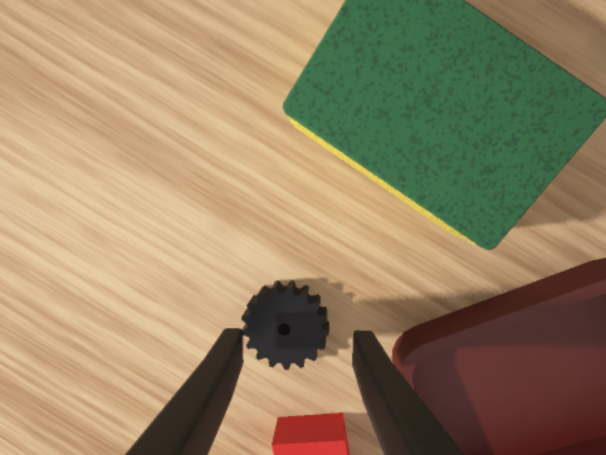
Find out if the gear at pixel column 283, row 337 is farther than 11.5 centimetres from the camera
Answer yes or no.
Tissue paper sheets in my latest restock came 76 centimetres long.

yes

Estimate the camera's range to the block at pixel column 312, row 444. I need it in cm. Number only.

16.1

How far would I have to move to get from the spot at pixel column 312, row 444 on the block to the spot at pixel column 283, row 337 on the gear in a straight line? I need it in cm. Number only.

5.8

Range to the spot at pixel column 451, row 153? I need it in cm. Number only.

11.6

